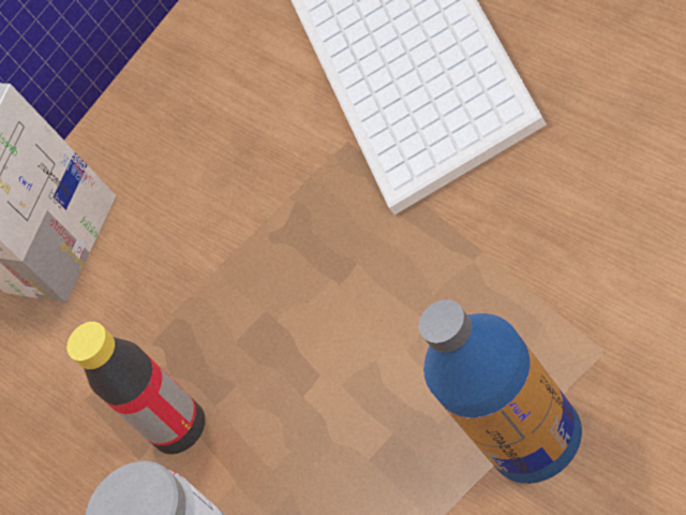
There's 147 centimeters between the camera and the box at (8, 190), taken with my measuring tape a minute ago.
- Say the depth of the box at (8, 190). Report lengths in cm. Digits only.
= 147
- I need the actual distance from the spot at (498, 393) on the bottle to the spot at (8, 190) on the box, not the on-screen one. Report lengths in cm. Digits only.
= 43
